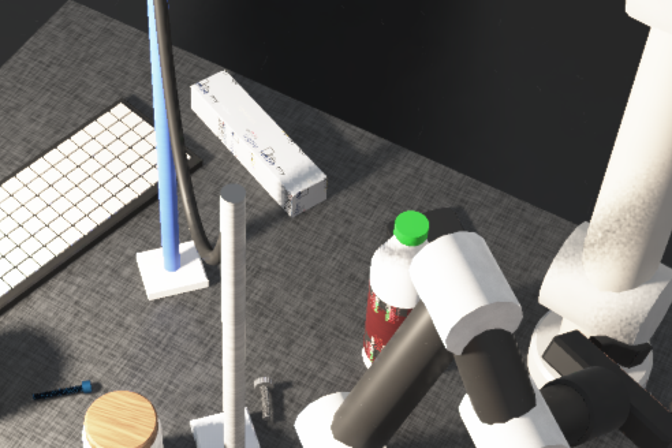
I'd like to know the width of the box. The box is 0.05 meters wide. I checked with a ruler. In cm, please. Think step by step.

Actual span = 5.0 cm (from the question)
There's nothing to calculate: the width is 5.0 cm.
